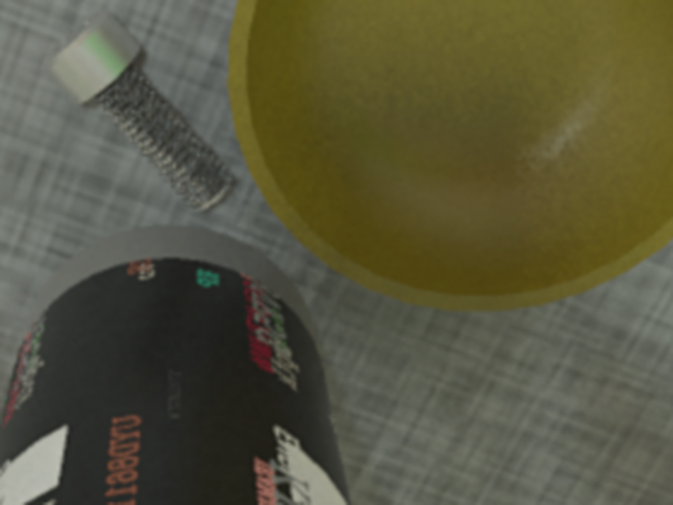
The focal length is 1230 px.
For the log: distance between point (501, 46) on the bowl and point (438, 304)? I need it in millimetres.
About 47mm
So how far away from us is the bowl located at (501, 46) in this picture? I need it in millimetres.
About 221mm
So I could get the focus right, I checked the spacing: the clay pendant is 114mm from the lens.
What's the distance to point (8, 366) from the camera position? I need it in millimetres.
About 242mm
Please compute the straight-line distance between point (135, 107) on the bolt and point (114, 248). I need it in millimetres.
About 30mm
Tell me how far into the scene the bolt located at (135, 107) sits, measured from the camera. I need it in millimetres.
About 210mm
